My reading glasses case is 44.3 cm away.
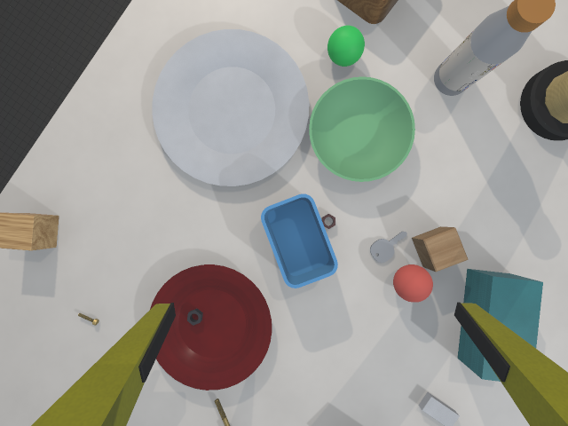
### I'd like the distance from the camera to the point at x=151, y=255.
The z-distance from the camera to the point at x=151, y=255 is 40.4 cm.

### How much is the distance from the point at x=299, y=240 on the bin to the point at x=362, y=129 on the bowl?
Measured point to point, the point at x=299, y=240 on the bin and the point at x=362, y=129 on the bowl are 15.6 cm apart.

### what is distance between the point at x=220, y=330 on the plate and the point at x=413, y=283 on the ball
Measured point to point, the point at x=220, y=330 on the plate and the point at x=413, y=283 on the ball are 23.3 cm apart.

